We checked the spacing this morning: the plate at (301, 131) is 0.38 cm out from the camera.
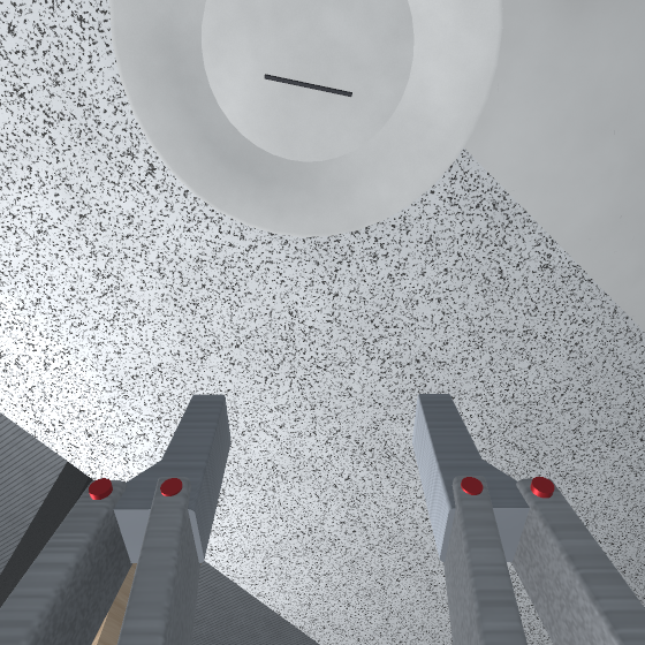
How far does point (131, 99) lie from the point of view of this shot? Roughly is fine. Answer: 0.35 meters
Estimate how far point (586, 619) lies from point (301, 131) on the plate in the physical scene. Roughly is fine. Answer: 0.36 meters
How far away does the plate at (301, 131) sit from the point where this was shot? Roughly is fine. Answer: It looks closer to 0.38 meters, so I'd double-check that 0.38 cm.
